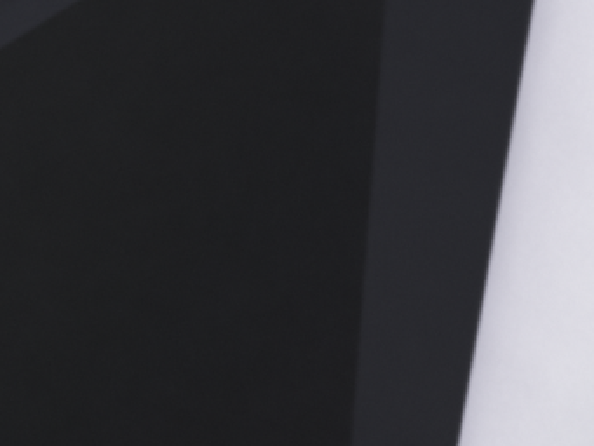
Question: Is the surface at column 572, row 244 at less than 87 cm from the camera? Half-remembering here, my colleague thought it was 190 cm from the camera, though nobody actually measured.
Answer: yes

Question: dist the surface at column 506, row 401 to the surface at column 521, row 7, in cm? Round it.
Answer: 228 cm

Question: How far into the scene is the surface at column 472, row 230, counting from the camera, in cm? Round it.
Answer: 210 cm

